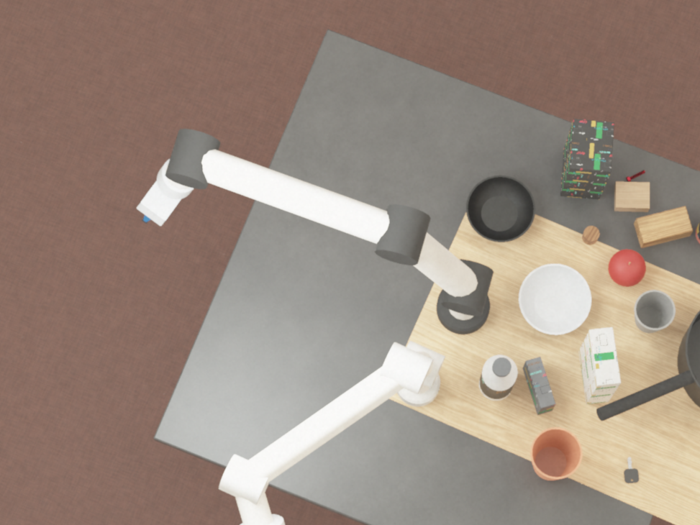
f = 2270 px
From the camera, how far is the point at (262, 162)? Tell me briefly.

Roughly 4.63 meters from the viewpoint.

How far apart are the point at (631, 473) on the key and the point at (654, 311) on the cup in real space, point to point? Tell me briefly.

About 0.27 meters, straight-line.

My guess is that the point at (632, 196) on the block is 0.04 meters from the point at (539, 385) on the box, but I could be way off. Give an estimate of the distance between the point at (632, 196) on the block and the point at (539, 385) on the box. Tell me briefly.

roughly 0.37 meters

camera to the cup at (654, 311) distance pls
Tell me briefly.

3.76 meters from the camera.

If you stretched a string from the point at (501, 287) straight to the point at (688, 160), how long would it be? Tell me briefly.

Roughly 0.99 meters.

